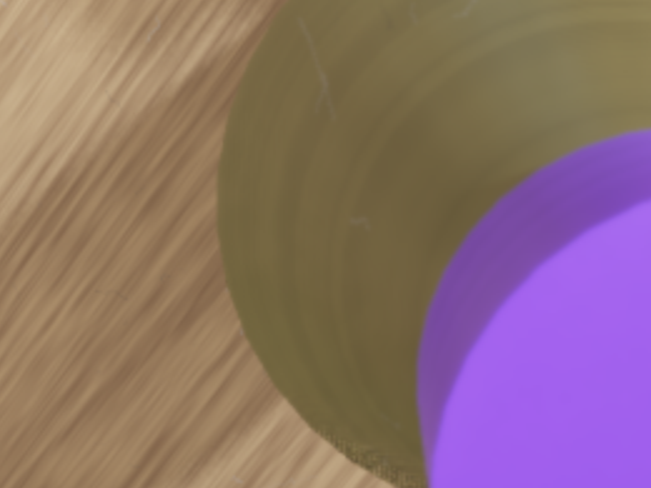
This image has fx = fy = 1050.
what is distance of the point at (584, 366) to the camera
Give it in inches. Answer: 1.9
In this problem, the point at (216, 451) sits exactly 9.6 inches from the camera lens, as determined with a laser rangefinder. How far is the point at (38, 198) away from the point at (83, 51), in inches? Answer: 1.3
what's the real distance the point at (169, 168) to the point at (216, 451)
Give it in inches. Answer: 2.6
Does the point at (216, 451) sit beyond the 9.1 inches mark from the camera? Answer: yep
